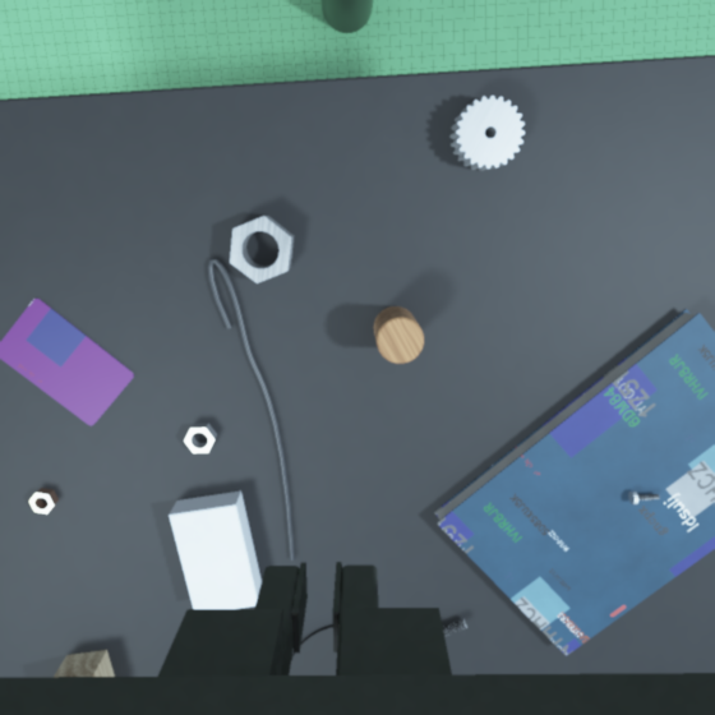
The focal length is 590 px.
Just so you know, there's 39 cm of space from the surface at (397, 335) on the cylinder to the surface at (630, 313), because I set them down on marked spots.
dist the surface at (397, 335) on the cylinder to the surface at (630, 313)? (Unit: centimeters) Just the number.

39

